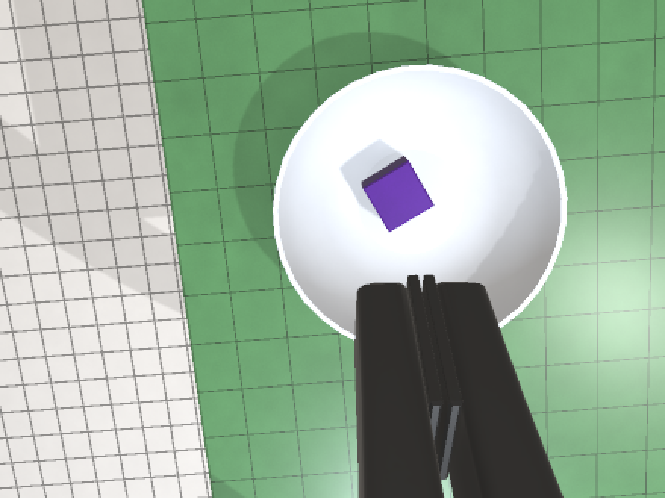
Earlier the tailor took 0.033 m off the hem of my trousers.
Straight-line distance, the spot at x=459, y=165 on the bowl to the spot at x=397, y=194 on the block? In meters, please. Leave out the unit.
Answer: 0.053
